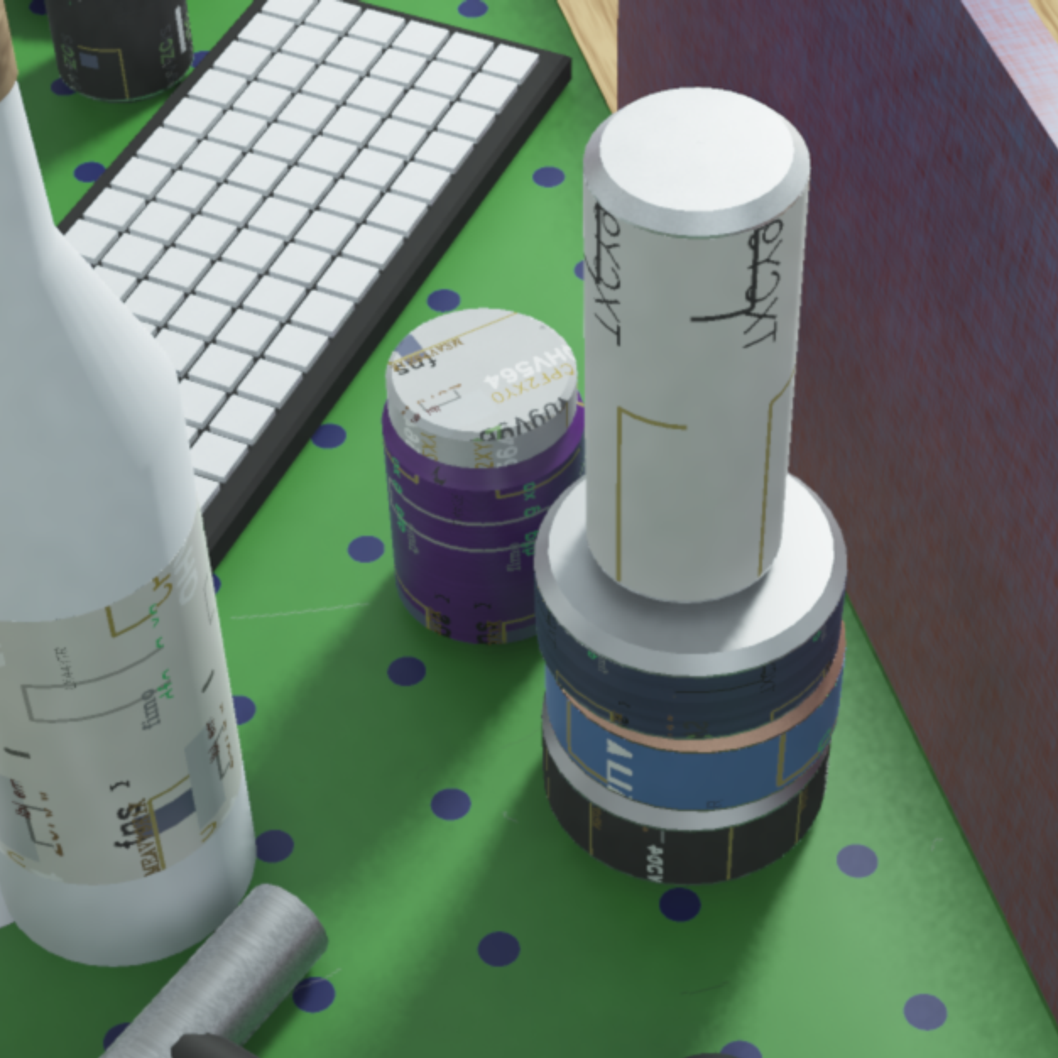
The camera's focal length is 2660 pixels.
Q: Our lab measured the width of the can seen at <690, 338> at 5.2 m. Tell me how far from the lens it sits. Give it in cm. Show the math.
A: 5.2 m can't be right, so I'll go by the picture.
Physical span ≈ 5.2 cm
Edge pixels: (585, 345), (796, 345)
Apparent span = 796 − 585 = 211 px
Distance = focal length × physical span / apparent span = 2660 × 5.2 / 211 = 65.6 cm
